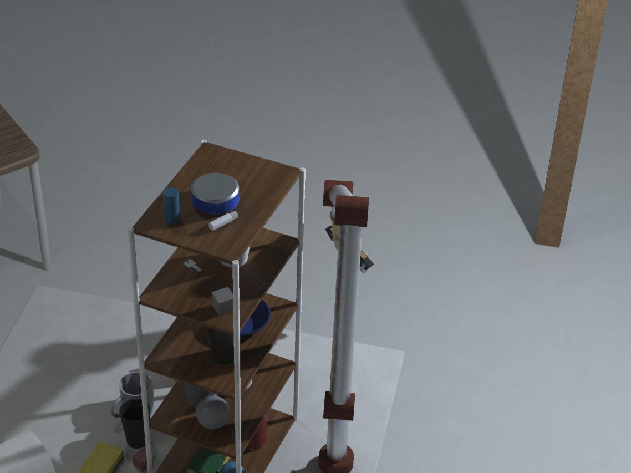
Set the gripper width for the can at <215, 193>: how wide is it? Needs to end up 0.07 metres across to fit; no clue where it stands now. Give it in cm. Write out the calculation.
Distance from the camera ≈ 234.9 cm
Edge pixels: (191, 194), (238, 194)
Size in the image = 238 - 191 = 47 px
Focal length ≈ 1330 px
Actual size = distance from the camera × size in the image / focal length = 234.9 × 47 / 1330 = 8.3 cm
